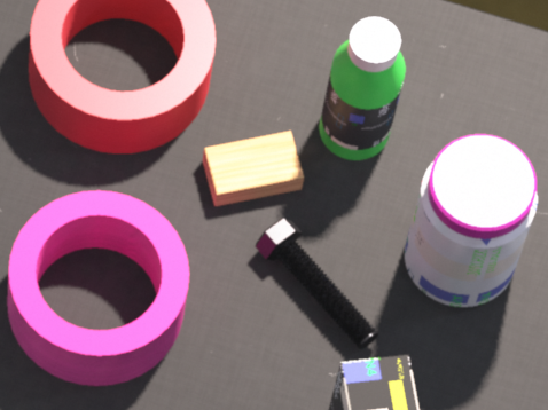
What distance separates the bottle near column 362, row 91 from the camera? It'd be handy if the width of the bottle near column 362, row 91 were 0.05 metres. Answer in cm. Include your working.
Physical size ≈ 4.3 cm
Edge pixels: (329, 80), (398, 97)
Size in the image = √((398 − 329)² + (97 − 80)²) = 71 px
Focal length ≈ 3850 px
Depth = focal length × physical size ÷ size in the image = 3850 × 4.3 ÷ 71 = 233.2 cm
